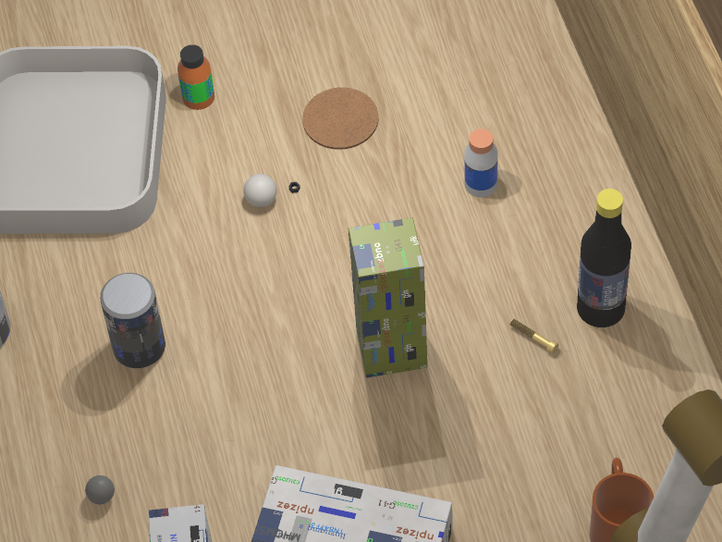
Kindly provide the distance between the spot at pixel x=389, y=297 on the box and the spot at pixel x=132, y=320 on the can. 0.31 meters
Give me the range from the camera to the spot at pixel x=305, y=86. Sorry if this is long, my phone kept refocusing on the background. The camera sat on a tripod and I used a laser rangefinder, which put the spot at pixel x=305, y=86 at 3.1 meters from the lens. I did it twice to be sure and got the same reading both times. 3.1 meters
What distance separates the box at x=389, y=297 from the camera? 2.7 meters
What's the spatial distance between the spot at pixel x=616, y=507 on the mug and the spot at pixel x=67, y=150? 0.88 meters
